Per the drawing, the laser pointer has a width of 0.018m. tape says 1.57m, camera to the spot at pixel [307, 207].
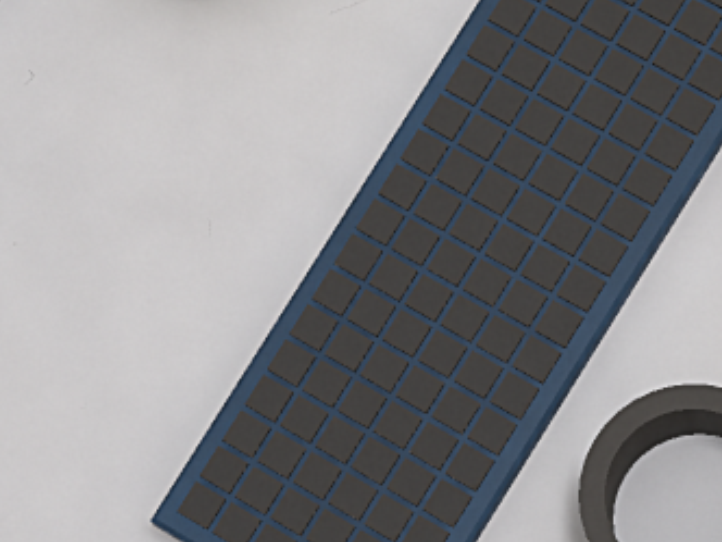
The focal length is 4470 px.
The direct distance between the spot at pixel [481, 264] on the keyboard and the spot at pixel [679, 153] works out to 0.08m.
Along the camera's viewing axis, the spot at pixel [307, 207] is 1.57m out.
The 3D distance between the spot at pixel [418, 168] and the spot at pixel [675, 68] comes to 0.1m.
